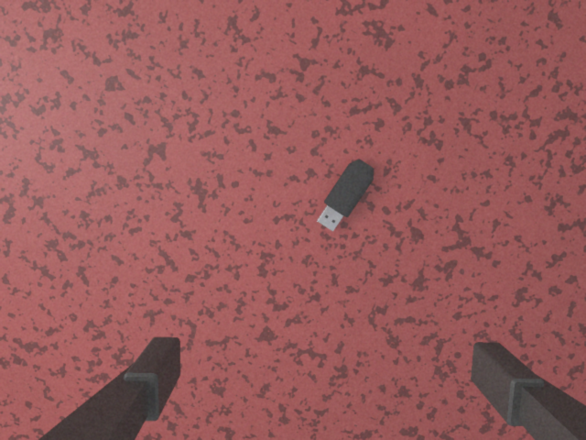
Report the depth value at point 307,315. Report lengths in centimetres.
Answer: Around 28 cm.
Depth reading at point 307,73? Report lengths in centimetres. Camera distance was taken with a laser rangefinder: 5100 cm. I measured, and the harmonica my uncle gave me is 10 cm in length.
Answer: 5100 cm can't be right. It looks like about 25.5 cm.
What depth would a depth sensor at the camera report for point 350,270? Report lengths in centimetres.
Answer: Around 27.5 cm.
